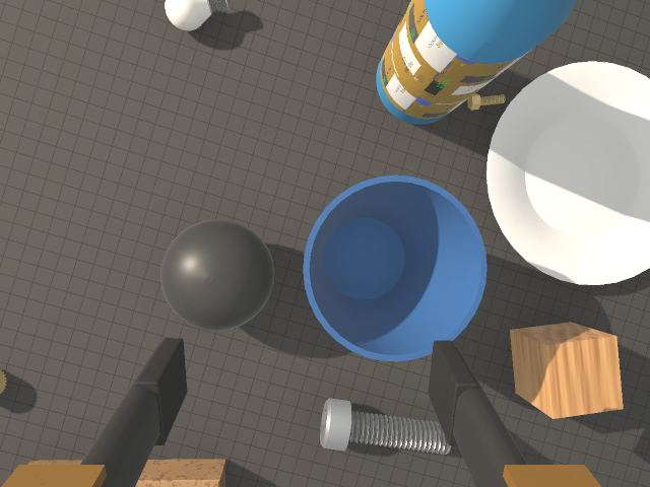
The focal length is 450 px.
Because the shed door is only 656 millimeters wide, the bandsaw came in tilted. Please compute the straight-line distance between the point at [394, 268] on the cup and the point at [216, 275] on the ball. 127 millimeters
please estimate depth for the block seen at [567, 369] 278 millimeters
